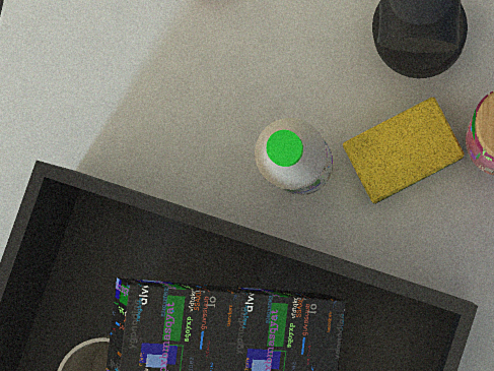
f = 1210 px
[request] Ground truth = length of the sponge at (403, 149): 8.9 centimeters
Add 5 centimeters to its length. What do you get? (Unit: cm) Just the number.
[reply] 13.9
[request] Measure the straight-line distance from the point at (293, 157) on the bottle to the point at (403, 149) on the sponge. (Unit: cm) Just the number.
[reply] 14.4
